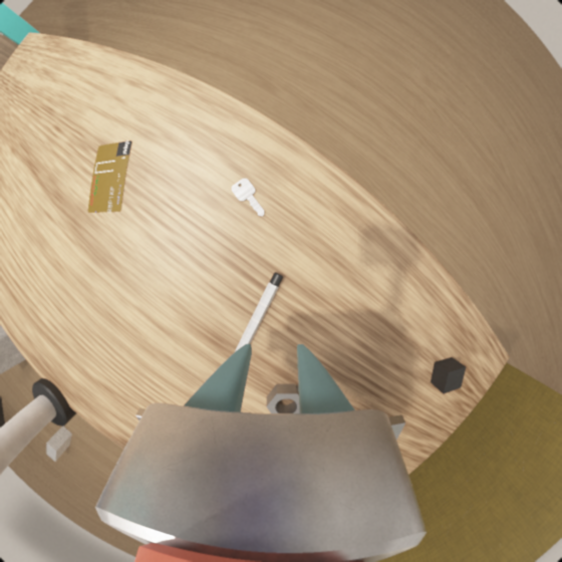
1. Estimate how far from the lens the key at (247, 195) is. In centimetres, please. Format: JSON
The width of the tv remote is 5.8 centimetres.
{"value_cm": 23}
